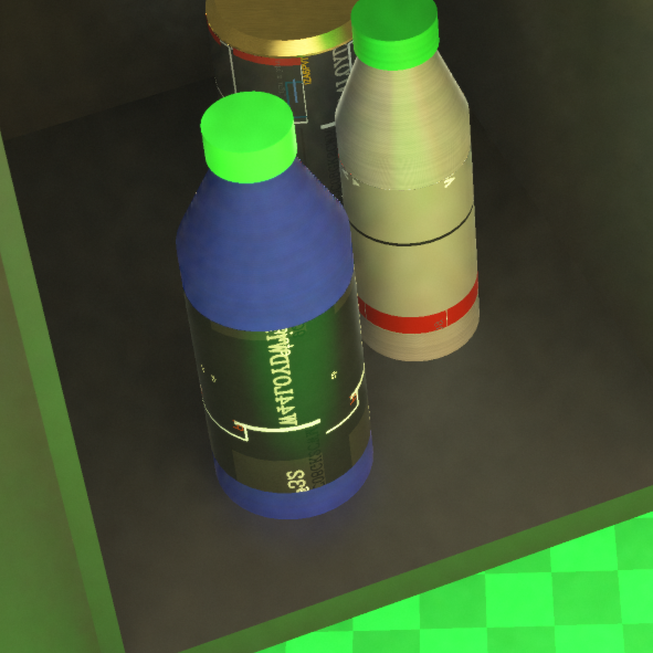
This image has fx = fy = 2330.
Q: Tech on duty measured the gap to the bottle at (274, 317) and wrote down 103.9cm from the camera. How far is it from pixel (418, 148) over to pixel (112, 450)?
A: I get 22.5cm.
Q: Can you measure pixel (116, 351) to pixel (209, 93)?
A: 21.1cm
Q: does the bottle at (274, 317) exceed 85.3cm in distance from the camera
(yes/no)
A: yes
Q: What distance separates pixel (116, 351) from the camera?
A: 122.9cm from the camera.
